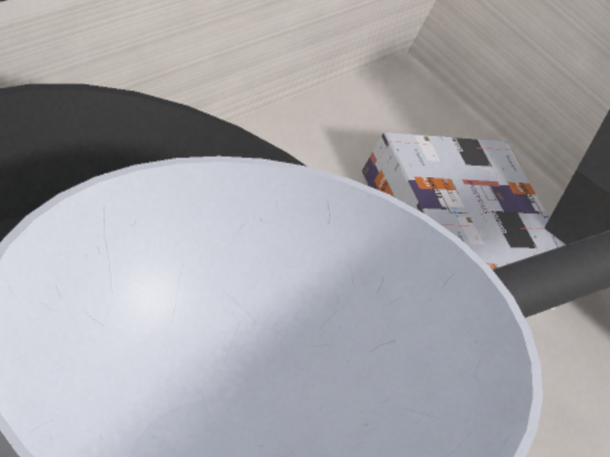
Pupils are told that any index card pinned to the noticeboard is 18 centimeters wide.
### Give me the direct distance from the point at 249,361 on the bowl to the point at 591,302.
28.1 centimeters

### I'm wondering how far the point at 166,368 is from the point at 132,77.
16.8 centimeters

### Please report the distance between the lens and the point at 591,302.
79.7 centimeters

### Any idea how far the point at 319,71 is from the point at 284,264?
27.1 centimeters

